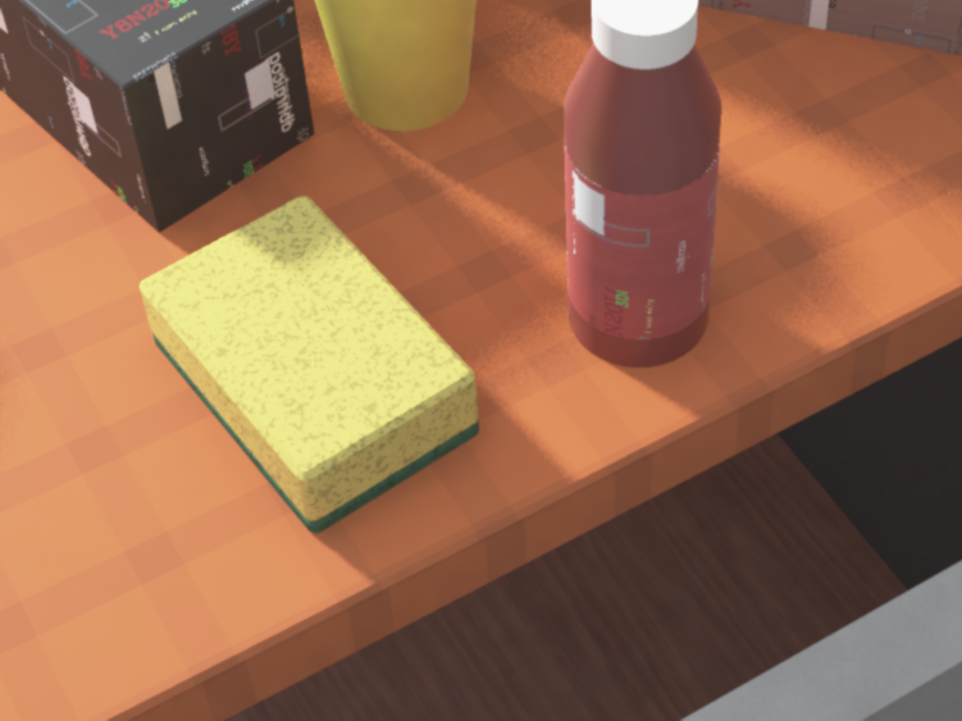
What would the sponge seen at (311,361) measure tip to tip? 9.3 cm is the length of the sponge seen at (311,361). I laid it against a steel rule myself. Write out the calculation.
Actual size = 9.3 cm (from the question)
Answer: 9.3 cm
